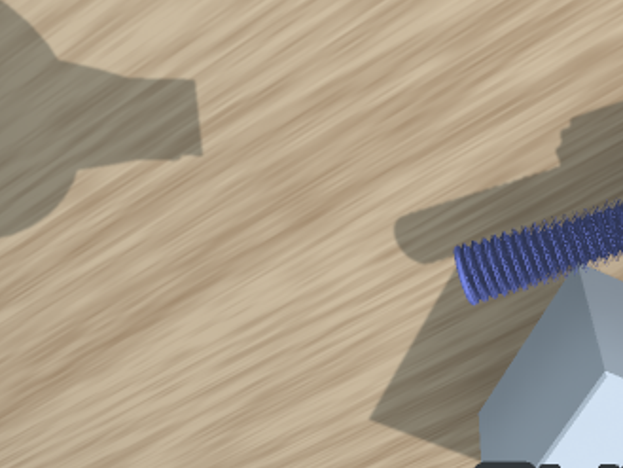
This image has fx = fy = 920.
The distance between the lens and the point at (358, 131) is 23 cm.
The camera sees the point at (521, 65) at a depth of 22 cm.
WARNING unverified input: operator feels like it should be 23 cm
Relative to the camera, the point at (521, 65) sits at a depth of 22 cm.
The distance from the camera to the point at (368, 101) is 23 cm.
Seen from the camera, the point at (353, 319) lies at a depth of 26 cm.
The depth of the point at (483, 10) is 21 cm.
